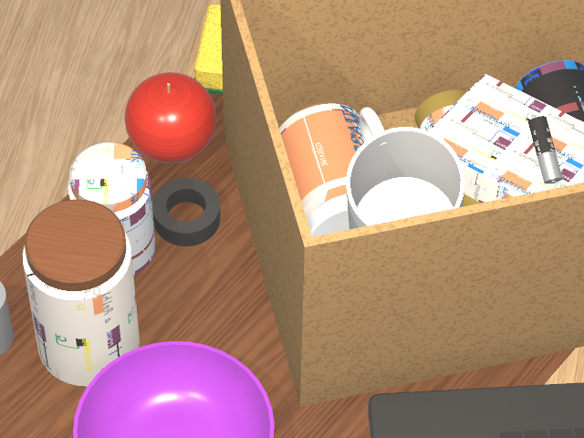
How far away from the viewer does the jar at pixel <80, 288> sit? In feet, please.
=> 4.9 feet
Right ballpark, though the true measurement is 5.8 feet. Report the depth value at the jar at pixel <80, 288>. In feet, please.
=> 5.8 feet
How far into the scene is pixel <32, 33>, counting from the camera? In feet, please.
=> 10.8 feet
